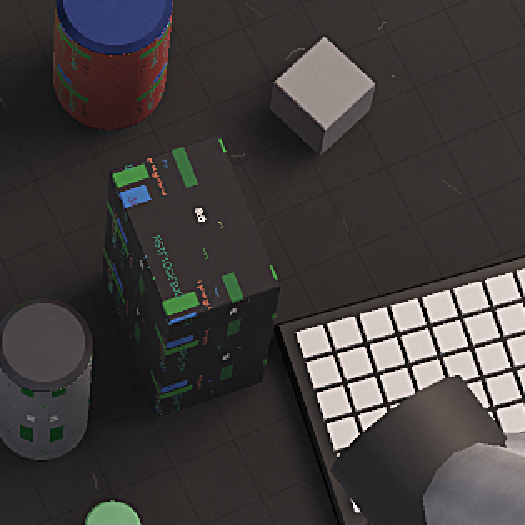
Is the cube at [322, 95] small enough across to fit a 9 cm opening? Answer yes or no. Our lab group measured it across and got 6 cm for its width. Yes
